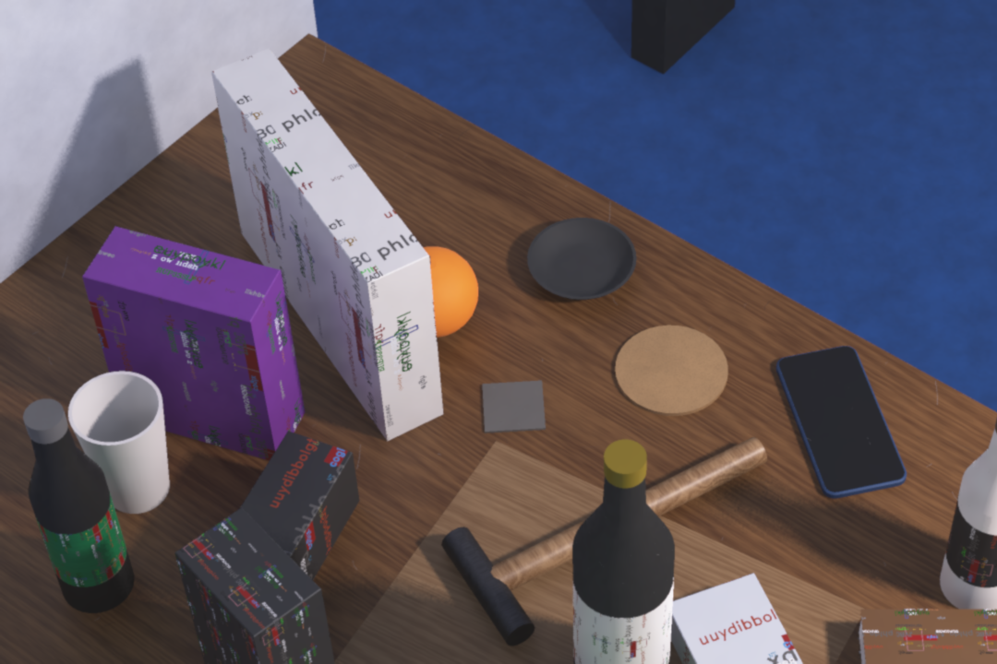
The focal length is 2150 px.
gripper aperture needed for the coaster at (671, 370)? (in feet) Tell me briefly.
I'd estimate 0.3 feet.
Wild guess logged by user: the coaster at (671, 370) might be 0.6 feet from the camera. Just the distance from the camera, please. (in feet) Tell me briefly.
That's 6.3 feet.
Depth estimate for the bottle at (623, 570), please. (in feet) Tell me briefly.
Its depth is about 5.1 feet.
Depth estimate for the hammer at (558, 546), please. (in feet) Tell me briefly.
About 5.9 feet.
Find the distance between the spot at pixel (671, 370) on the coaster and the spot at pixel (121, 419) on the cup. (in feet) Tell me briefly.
Somewhere around 1.6 feet.
